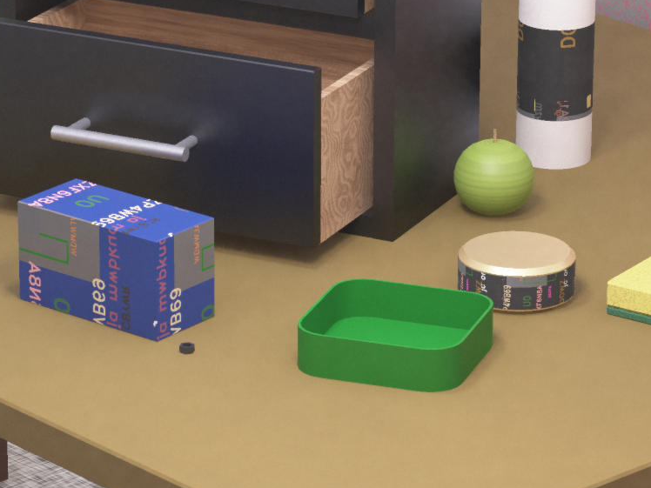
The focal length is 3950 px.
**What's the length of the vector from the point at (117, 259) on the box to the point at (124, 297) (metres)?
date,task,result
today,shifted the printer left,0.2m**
0.03m

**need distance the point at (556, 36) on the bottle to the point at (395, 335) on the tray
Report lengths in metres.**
0.4m

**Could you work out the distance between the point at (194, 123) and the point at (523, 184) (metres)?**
0.26m

